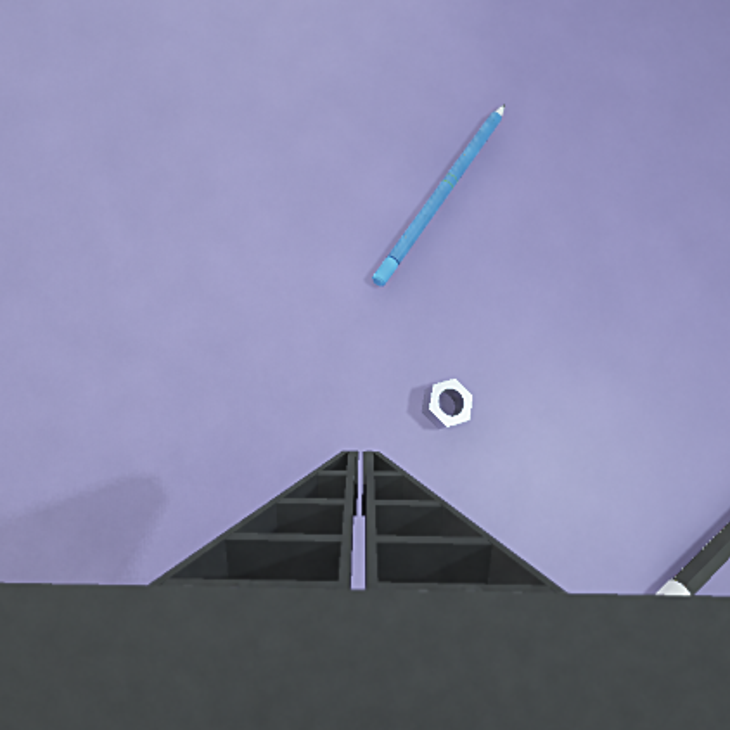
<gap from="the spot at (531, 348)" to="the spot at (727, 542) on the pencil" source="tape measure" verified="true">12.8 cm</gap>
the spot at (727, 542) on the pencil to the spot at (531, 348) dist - 12.8 cm
